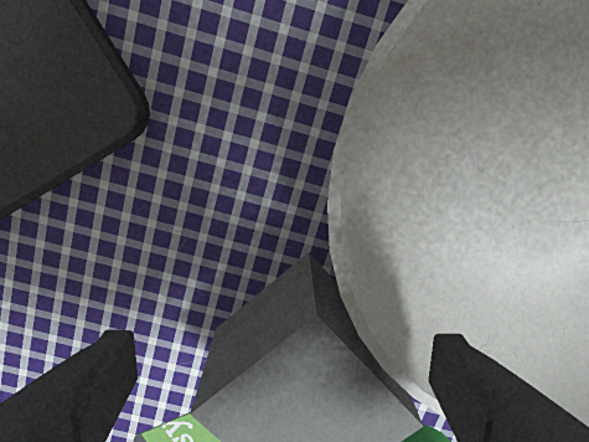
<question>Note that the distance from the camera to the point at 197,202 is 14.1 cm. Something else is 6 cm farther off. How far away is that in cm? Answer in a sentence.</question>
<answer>That comes to 20.1 cm.</answer>
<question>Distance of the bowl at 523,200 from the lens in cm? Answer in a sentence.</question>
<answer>The depth is 13.8 cm.</answer>
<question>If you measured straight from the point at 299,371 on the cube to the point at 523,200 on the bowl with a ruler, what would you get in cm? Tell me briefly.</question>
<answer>8.8 cm</answer>
